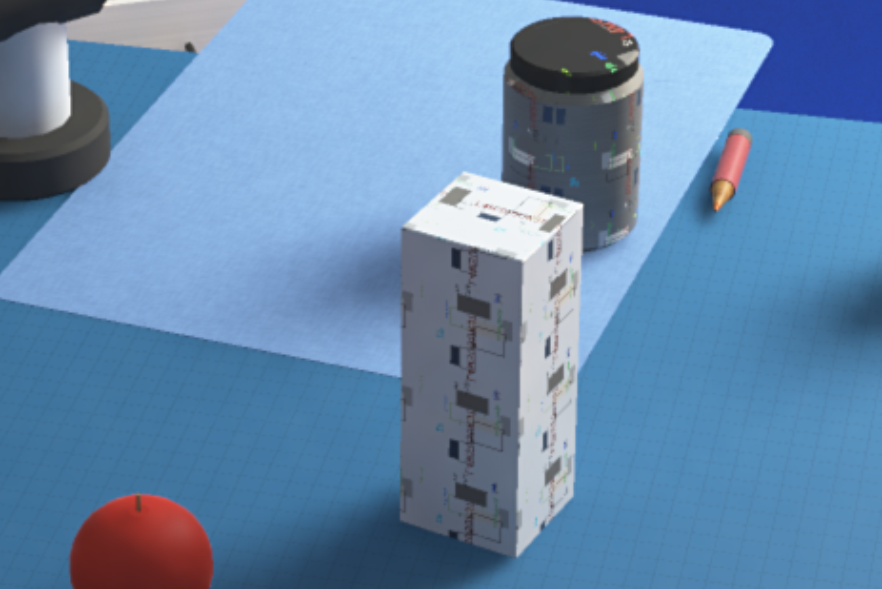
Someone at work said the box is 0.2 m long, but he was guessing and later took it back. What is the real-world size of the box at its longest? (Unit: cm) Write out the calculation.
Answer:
Distance ≈ 184.5 cm
Opposite edges: (481, 546), (493, 179)
Apparent size = √((493 - 481)² + (546 - 179)²) = 367 px
Focal length ≈ 3430 px
True size = distance · apparent size / focal length = 184.5 · 367 / 3430 = 19.7 cm
